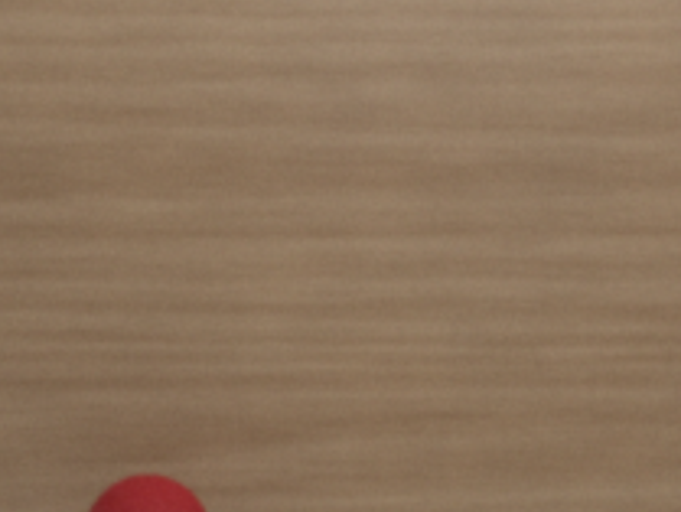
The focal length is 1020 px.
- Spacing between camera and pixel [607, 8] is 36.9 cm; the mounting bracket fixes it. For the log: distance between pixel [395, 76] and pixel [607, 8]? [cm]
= 7.4
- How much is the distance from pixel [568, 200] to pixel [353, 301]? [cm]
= 7.9
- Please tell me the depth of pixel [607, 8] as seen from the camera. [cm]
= 36.9
